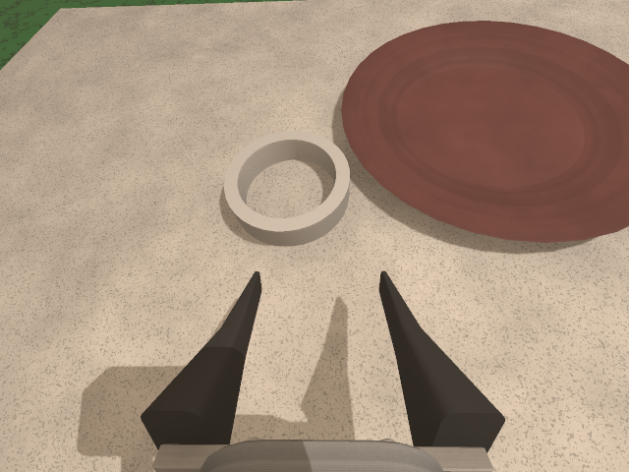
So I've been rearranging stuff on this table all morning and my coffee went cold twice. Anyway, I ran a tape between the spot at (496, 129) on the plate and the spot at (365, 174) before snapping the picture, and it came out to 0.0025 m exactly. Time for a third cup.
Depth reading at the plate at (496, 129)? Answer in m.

0.253 m

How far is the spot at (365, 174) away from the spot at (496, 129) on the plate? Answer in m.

It looks closer to 0.123 m, so I'd double-check that 0.0025 m.

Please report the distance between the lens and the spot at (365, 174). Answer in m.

0.247 m

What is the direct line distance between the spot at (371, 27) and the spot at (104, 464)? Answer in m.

0.463 m

